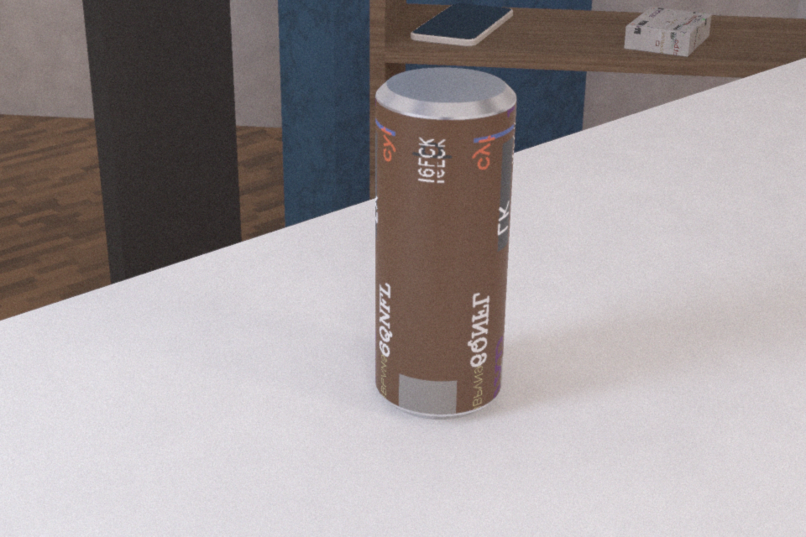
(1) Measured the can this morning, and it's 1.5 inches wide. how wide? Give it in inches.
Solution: 1.5 inches
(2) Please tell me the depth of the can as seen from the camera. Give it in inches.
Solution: 13.5 inches
